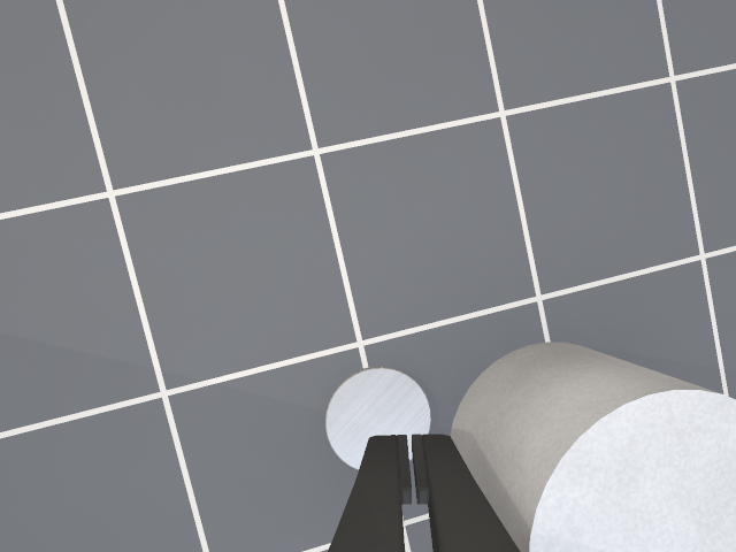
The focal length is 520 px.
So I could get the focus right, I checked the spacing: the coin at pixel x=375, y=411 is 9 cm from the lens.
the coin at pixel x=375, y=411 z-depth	9 cm
